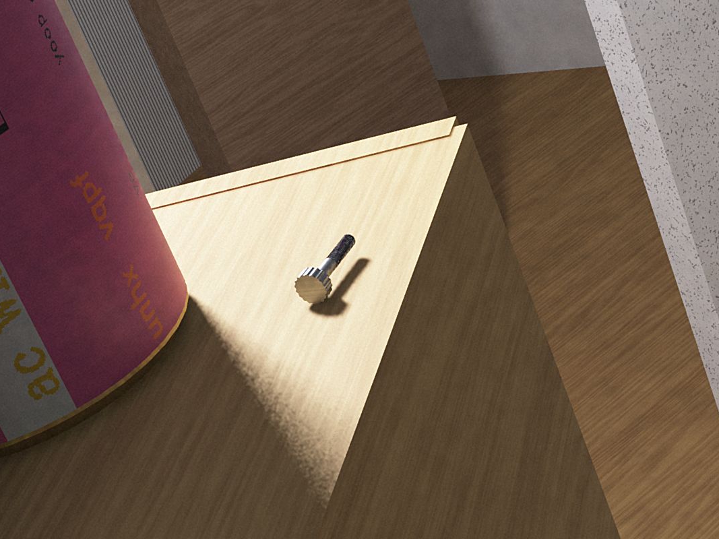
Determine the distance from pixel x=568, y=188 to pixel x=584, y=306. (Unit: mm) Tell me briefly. Around 506 mm, point to point.
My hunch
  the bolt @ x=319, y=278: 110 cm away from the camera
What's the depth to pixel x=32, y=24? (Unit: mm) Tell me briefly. It's roughly 329 mm from the lens.
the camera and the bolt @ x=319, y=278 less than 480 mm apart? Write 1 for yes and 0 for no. 1
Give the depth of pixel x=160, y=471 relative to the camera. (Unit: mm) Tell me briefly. About 318 mm.
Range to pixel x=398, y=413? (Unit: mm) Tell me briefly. Its depth is about 327 mm.
